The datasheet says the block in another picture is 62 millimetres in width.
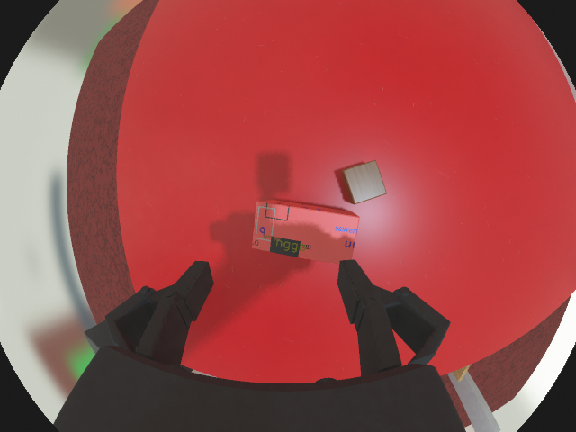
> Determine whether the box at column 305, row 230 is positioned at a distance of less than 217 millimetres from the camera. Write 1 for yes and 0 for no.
1
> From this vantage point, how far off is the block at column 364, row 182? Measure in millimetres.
The camera is 166 millimetres from the block at column 364, row 182.
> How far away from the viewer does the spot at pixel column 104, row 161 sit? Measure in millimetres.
1529 millimetres from the camera.
